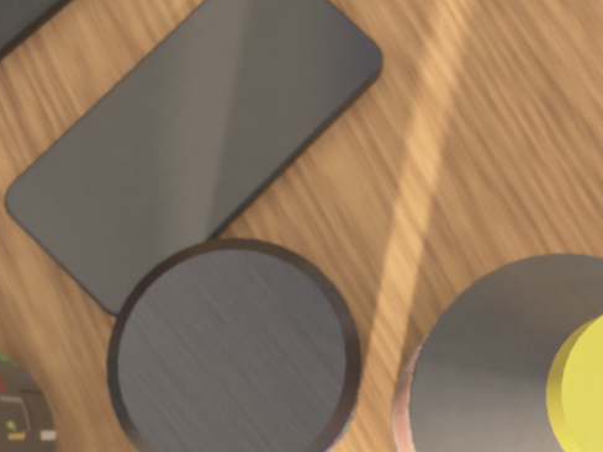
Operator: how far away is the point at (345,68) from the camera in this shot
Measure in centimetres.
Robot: 39 cm
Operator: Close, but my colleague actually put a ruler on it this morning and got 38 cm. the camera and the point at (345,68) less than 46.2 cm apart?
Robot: yes
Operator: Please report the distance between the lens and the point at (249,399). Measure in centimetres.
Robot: 24.7 cm
